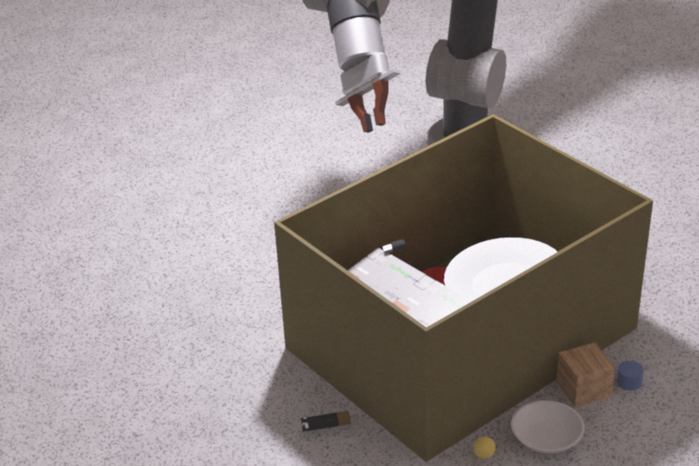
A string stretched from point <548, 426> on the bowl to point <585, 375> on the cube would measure 8 centimetres.
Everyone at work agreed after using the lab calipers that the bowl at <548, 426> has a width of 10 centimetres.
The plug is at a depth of 199 centimetres.
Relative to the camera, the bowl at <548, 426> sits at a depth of 189 centimetres.
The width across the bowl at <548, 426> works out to 10 centimetres.
